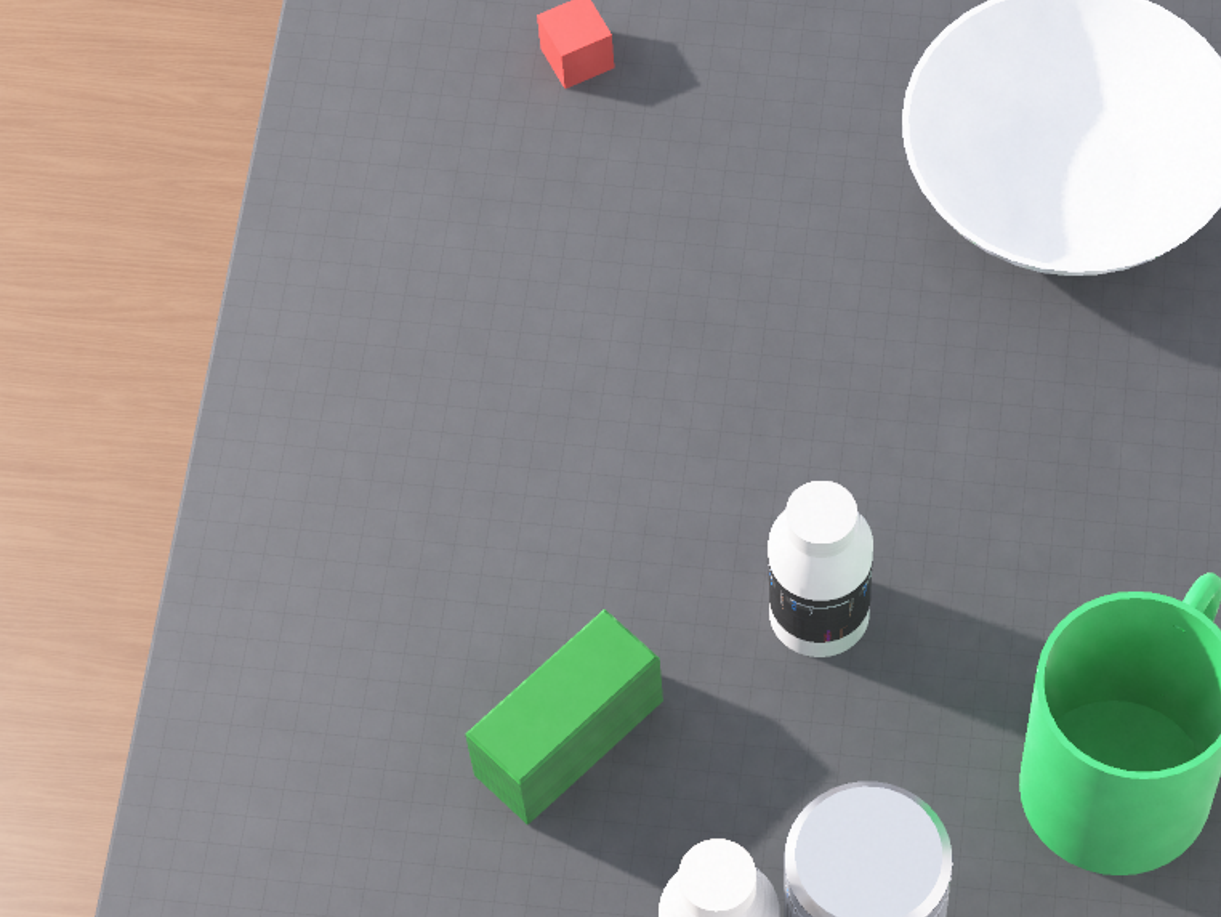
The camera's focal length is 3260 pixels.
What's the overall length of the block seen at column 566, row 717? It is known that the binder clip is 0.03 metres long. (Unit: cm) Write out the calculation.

Distance ≈ 139.9 cm
Edge pixels: (487, 788), (643, 645)
Size in the image = √((643 − 487)² + (788 − 645)²) = 212 px
Actual size = distance × size in the image / focal length = 139.9 × 212 / 3260 = 9.1 cm
